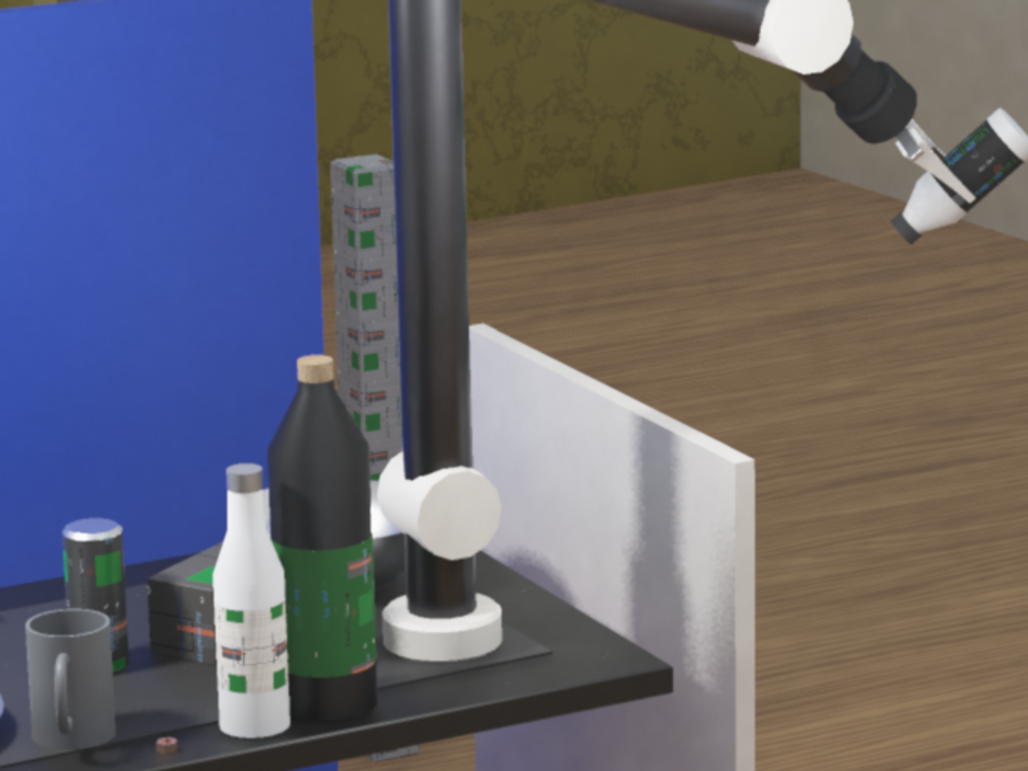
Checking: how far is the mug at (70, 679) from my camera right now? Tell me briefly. The camera is separated from the mug at (70, 679) by 11.3 feet.
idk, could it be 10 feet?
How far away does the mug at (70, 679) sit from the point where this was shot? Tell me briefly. The range from the camera to the mug at (70, 679) is 11.3 feet.
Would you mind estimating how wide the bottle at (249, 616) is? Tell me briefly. In reality, the bottle at (249, 616) is 0.2 feet wide.
